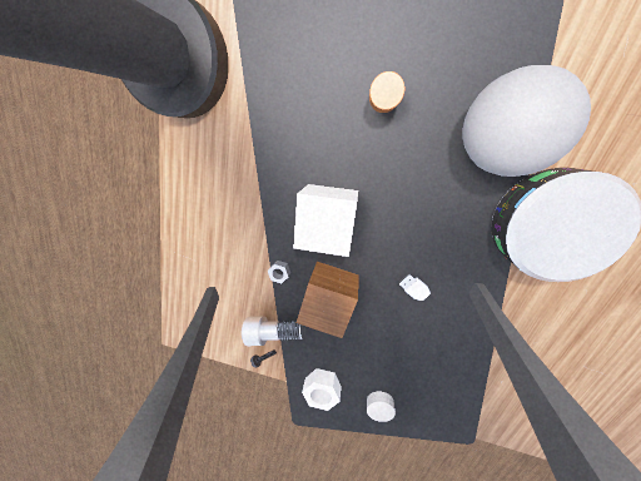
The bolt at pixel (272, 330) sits 28.4cm from the camera.
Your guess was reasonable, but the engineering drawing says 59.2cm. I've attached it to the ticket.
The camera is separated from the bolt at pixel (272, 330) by 59.2cm.
